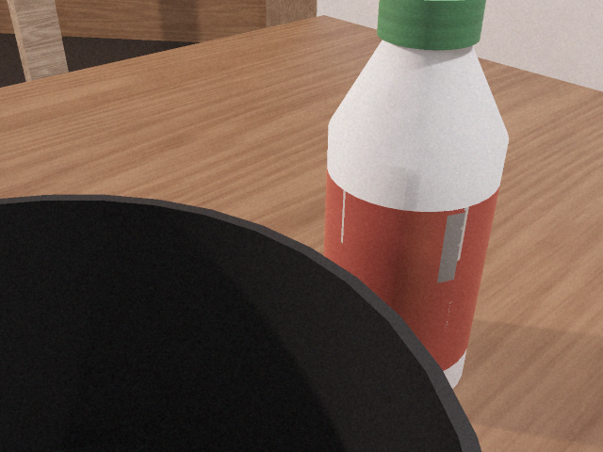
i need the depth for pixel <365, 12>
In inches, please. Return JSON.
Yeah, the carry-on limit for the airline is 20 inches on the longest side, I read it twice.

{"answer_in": 26.3}

